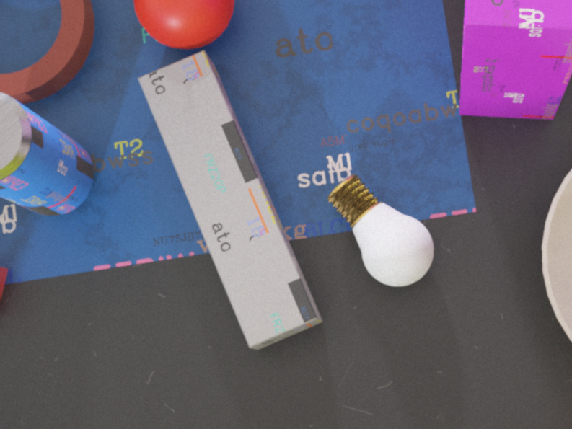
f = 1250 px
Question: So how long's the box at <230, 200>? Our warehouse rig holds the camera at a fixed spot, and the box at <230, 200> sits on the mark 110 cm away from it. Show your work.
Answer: Distance from the camera ≈ 110.0 cm (as stated)
Edges: (171, 63), (287, 336)
Size in the image = √((287 − 171)² + (336 − 63)²) = 297 px
Real size = distance from the camera × size in the image / focal length = 110.0 × 297 / 1250 = 26.1 cm
